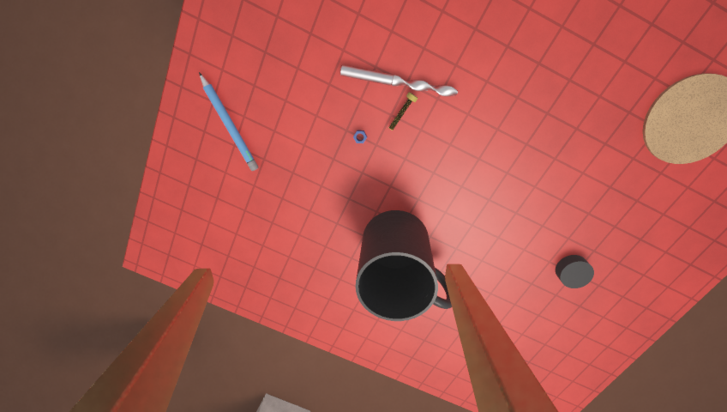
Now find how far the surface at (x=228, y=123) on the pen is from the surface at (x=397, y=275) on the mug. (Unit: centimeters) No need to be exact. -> They're about 26 centimeters apart.
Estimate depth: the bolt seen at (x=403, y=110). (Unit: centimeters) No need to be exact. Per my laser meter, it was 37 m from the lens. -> That 37 m doesn't fit this picture. I'd estimate 37 centimeters.
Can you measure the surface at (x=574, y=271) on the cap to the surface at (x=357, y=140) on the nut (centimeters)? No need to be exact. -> Looks like 29 centimeters.
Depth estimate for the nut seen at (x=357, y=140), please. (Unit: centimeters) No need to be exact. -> It's roughly 39 centimeters from the lens.
